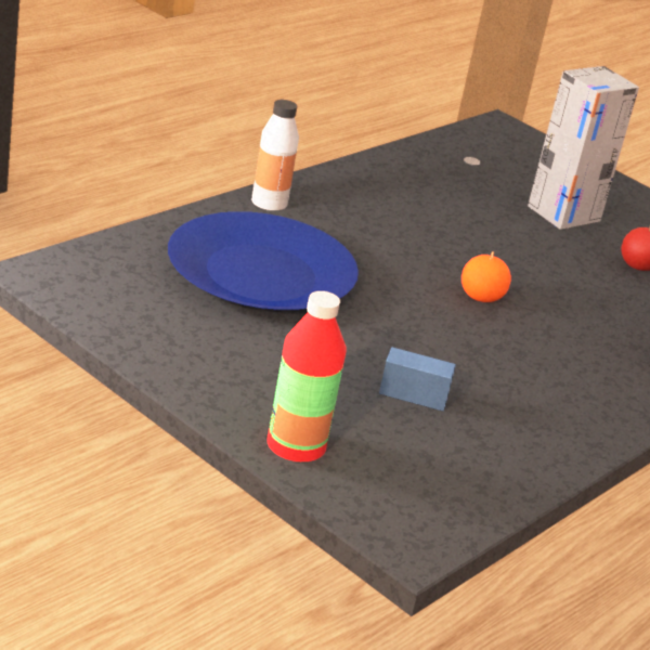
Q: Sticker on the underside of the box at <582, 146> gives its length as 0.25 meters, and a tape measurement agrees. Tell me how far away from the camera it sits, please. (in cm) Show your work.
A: Physical size = 25.0 cm (given)
Opposite edges: (558, 228), (604, 67)
Size in the image = sqrt((604 - 558)**2 + (228 - 67)**2) = 167 px
Focal length ~ 1550 px
Distance = focal length * physical size / size in the image = 1550 * 25.0 / 167 = 232.0 cm
